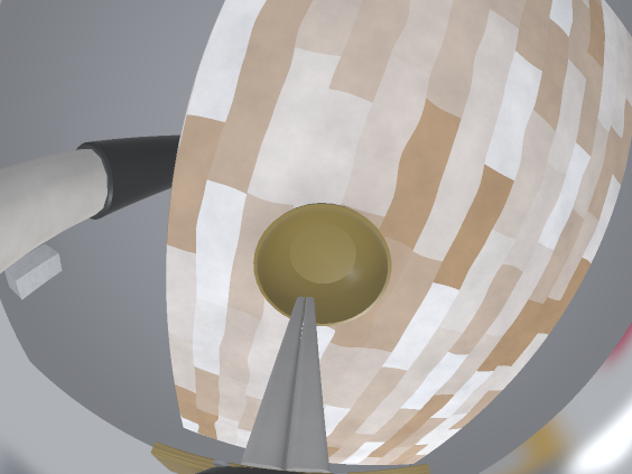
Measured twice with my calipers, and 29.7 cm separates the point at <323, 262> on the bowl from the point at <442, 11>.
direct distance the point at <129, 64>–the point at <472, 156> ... 167.4 cm
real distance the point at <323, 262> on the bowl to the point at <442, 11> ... 29.7 cm
